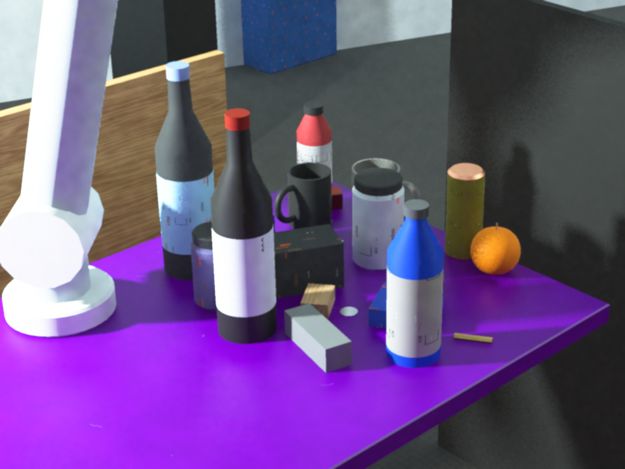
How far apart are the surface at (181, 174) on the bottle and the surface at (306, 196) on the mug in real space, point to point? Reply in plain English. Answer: Roughly 0.24 m.
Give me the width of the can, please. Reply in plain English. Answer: Looks like 0.05 m.
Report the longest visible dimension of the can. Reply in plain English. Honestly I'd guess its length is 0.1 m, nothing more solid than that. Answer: Around 0.14 m, longest side.
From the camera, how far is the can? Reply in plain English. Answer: Depth: 1.81 m.
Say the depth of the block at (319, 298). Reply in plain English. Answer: Approximately 1.71 m.
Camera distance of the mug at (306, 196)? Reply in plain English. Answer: I'd say 1.9 m.
